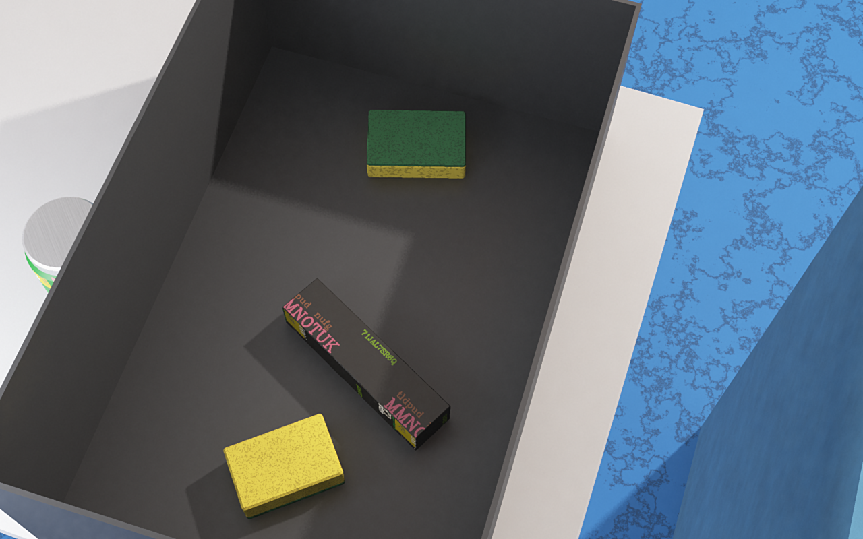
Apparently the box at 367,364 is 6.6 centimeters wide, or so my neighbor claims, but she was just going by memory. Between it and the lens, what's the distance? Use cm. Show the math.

Physical size ≈ 5.3 cm
Edge pixels: (346, 382), (385, 342)
Apparent size = √((385 - 346)² + (382 - 342)²) = 56 px
Focal length ≈ 1160 px
Depth = focal length × physical size / apparent size = 1160 × 5.3 / 56 = 109.8 cm
